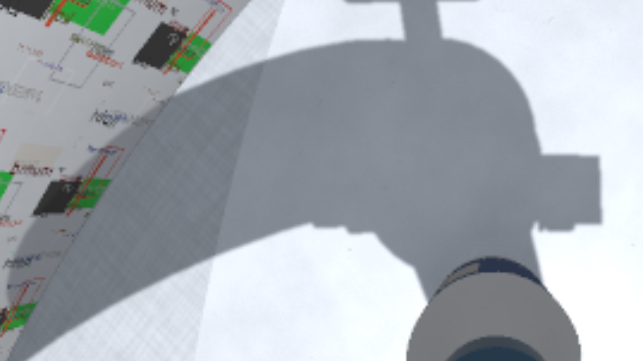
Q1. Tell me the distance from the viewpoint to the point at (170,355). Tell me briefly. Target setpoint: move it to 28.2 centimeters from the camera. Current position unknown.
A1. The point at (170,355) sits about 30.6 centimeters away.

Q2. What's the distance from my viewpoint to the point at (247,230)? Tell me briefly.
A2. 29.7 centimeters, roughly.

